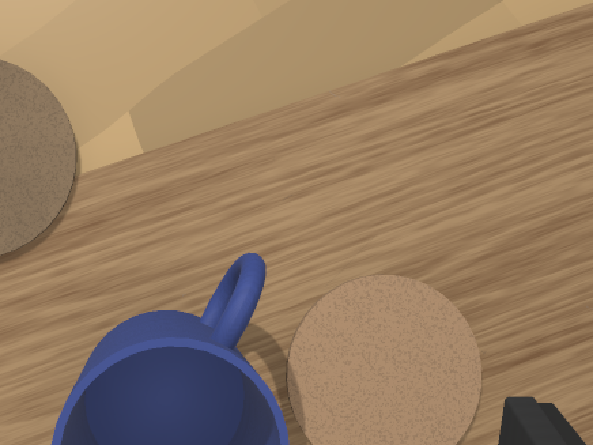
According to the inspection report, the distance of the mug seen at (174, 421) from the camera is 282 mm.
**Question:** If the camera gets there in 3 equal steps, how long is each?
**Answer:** 94 mm

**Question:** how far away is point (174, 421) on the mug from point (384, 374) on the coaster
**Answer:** 83 mm

